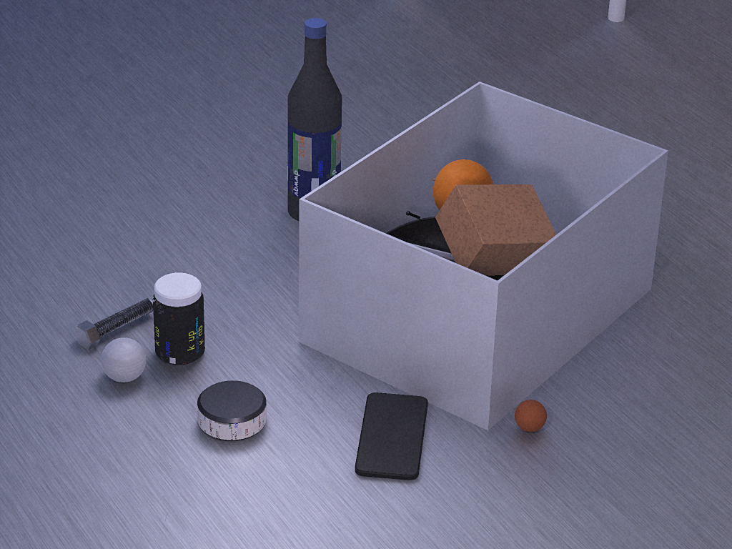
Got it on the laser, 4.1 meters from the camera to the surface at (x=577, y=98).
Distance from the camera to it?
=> 4.1 meters.
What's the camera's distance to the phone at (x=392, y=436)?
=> 3.14 meters.
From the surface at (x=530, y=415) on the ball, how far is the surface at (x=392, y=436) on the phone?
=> 0.22 meters.
